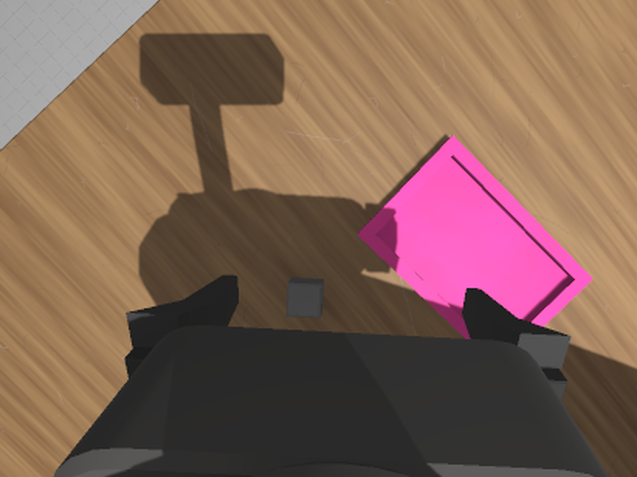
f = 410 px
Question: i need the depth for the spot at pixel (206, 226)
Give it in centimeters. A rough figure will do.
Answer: ~27 cm

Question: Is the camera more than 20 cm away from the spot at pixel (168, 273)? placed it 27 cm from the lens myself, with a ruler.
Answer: yes

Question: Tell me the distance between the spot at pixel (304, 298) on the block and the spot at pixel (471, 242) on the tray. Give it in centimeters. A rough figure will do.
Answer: ~11 cm

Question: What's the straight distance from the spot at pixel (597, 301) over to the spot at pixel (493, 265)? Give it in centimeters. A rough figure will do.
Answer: ~7 cm

